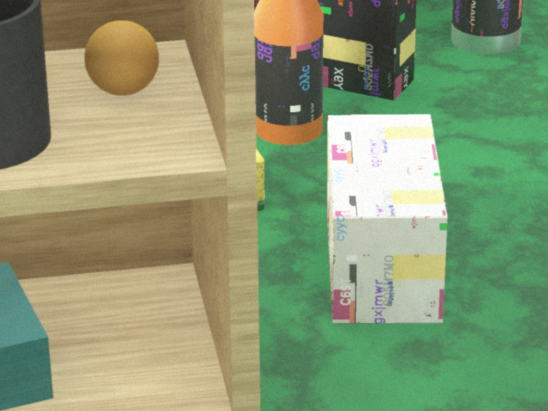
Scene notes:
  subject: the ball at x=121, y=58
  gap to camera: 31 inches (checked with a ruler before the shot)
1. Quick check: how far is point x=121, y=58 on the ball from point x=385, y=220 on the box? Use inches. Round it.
6 inches
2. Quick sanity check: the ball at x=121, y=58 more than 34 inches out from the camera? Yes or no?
no
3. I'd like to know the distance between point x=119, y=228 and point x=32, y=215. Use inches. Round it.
2 inches
